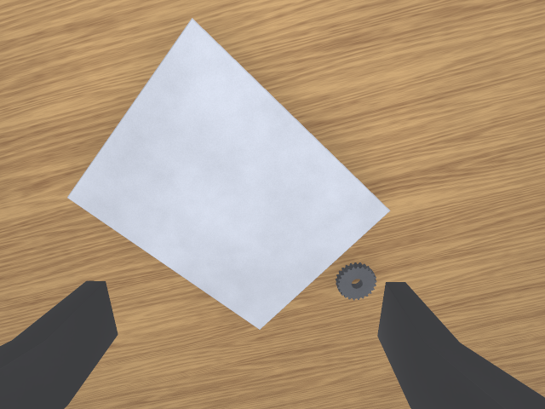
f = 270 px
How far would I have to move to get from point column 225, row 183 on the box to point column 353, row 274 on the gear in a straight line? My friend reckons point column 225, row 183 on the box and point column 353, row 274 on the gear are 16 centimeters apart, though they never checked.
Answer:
Around 14.6 centimeters
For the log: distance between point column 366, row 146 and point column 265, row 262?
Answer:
Around 12.7 centimeters
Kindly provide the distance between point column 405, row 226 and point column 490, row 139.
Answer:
Around 9.6 centimeters
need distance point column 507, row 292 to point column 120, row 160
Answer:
Around 37.6 centimeters
